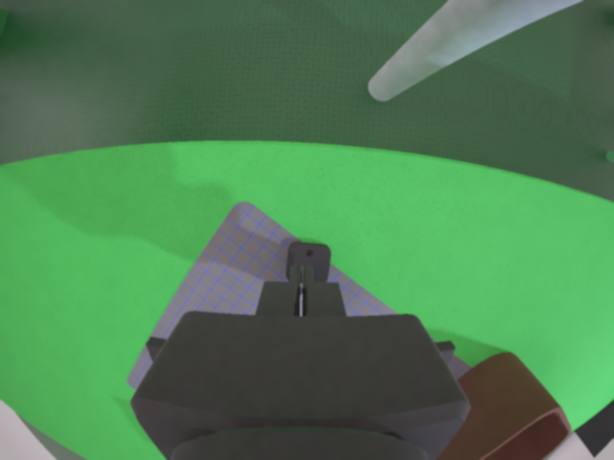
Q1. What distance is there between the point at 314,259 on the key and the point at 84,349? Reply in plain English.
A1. It's about 0.247 m.

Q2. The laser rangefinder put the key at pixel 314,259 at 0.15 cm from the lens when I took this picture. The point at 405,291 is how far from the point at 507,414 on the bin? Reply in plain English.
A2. Close to 0.138 m.

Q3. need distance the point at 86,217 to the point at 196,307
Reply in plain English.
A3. Looks like 0.106 m.

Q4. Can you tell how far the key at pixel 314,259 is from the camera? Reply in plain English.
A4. That 0.15 cm doesn't fit this picture. I'd estimate 0.154 m.

